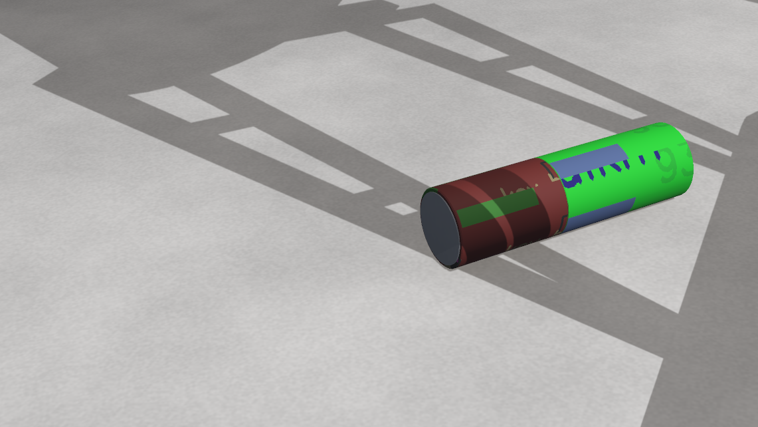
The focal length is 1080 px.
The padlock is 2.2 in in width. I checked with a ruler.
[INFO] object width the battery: 0.5 in
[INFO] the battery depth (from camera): 7.3 in
